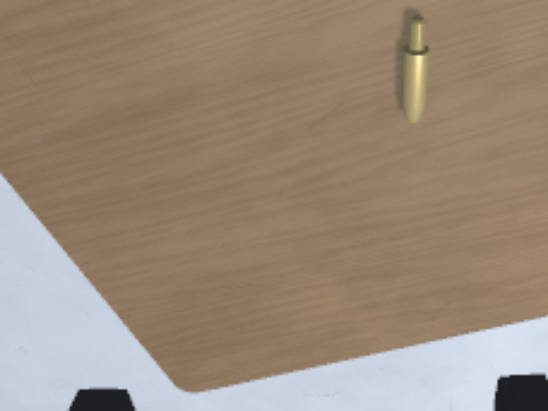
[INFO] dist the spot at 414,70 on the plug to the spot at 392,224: 0.077 metres
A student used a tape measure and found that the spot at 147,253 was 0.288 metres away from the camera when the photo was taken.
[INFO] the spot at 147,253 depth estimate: 0.288 metres
